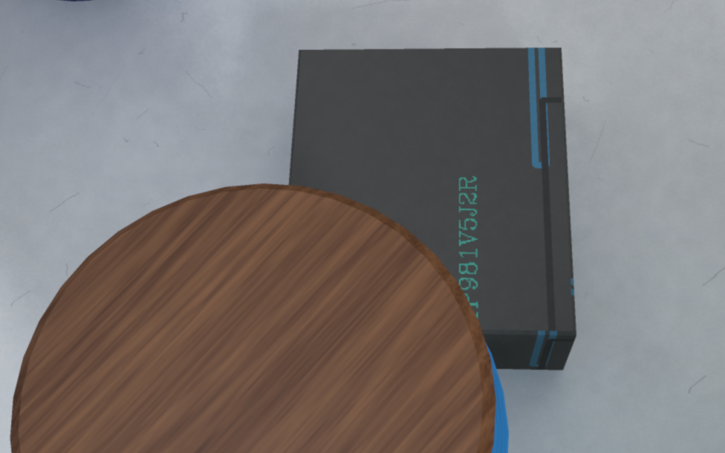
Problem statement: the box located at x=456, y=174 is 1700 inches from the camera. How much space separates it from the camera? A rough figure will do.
1700 inches can't be right. It looks like about 11 inches.
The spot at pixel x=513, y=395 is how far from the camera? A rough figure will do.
Approximately 11 inches.
